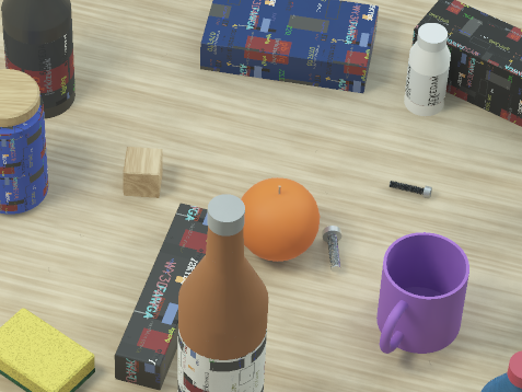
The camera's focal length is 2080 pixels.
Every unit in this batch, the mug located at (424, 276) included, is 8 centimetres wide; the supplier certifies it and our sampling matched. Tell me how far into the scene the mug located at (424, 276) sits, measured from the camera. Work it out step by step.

True size ≈ 8.0 cm (from the question)
Edge pixels: (379, 289), (464, 299)
Size in pixels = √((464 − 379)² + (299 − 289)²) = 86 px
Depth = focal length × true size ÷ size in pixels = 2080 × 8.0 ÷ 86 = 193.5 cm
